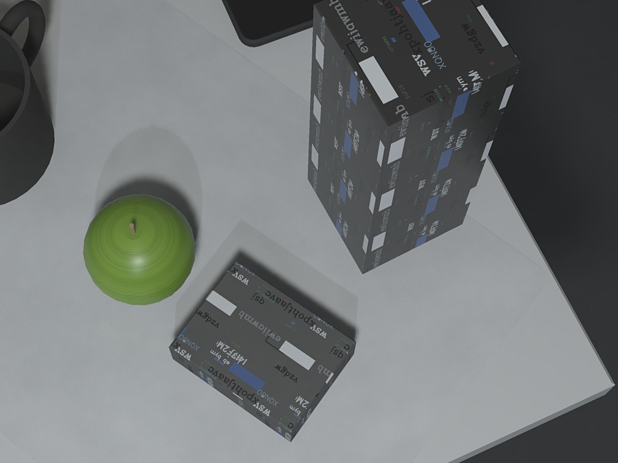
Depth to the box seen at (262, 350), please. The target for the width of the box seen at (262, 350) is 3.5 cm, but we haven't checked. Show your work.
Actual size ~ 8.7 cm
Edges: (201, 305), (325, 393)
Apparent size = sqrt((325 - 201)**2 + (393 - 305)**2) = 152 px
Focal length ~ 1240 px
Depth = focal length * actual size / apparent size = 1240 * 8.7 / 152 = 71.0 cm
